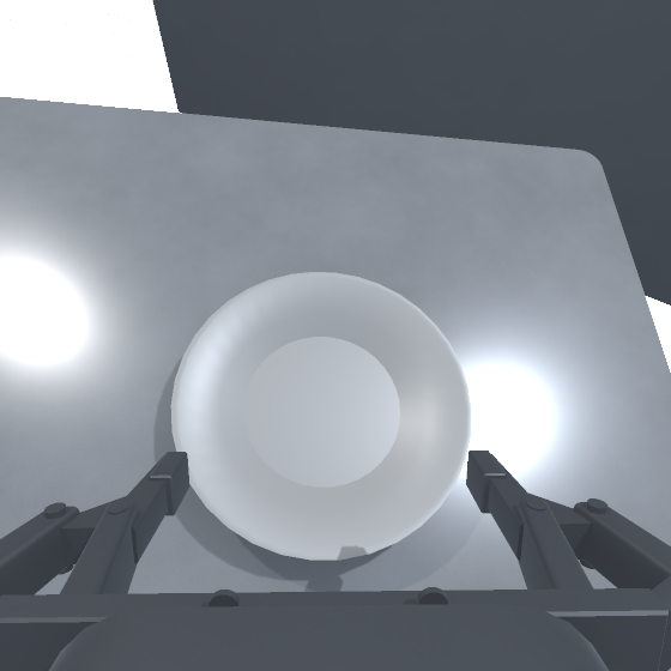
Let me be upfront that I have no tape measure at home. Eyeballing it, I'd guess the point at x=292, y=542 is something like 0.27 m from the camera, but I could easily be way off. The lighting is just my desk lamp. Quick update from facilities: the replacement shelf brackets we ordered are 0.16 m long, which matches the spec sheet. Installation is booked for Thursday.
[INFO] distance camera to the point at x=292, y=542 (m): 0.19
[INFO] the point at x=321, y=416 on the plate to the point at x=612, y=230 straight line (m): 0.24
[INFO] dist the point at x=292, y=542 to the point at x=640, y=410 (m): 0.2
